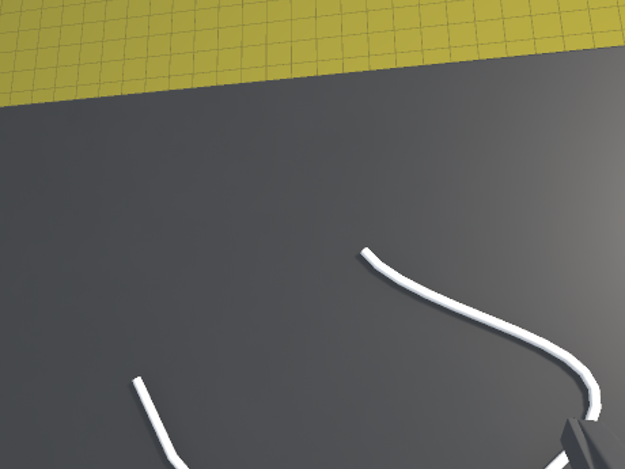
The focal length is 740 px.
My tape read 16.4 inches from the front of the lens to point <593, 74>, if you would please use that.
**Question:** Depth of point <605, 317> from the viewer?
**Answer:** 14.8 inches

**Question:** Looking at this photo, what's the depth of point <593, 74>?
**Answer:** 16.4 inches

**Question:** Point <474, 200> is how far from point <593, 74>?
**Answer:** 3.8 inches

